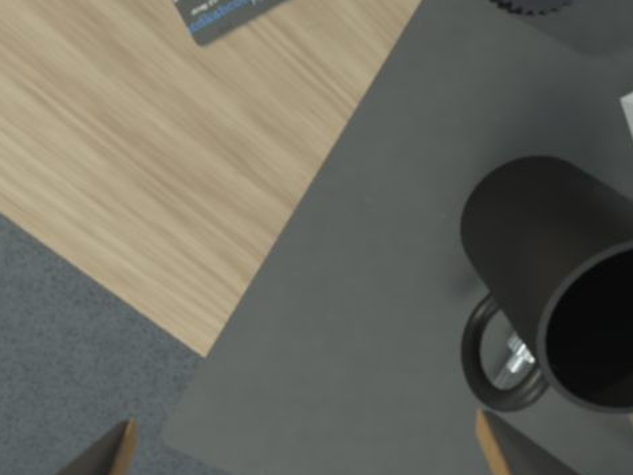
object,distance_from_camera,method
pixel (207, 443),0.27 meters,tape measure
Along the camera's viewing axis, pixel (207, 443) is 0.27 meters out.
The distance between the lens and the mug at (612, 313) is 0.206 meters.
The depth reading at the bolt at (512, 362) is 0.248 meters.
